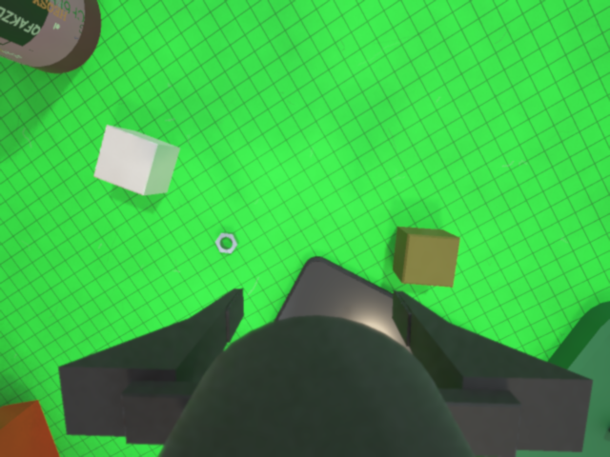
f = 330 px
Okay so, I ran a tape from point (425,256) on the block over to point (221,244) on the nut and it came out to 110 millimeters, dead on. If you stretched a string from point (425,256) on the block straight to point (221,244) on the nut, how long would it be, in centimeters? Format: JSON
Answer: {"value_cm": 11}
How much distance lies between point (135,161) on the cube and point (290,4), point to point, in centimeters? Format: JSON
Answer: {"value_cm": 11.1}
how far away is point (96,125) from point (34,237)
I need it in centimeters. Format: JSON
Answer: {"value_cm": 7.9}
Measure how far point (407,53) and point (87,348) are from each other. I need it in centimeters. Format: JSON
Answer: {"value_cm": 25.5}
